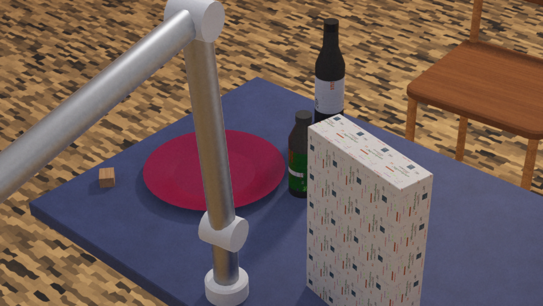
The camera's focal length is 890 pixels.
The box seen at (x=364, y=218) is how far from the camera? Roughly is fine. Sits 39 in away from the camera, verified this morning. 39 in
